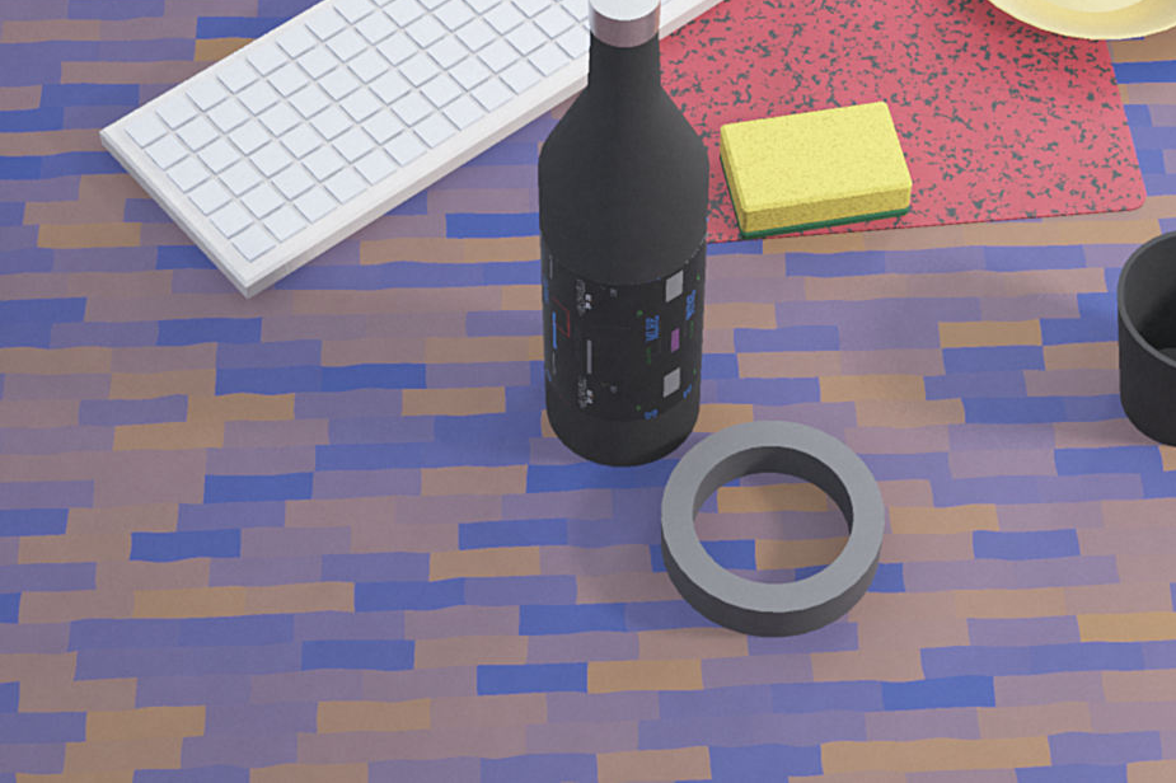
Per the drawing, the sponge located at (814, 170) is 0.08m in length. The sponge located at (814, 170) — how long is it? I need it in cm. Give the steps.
Real size ≈ 8.0 cm, as given
There's nothing to calculate: the length is 8.0 cm.
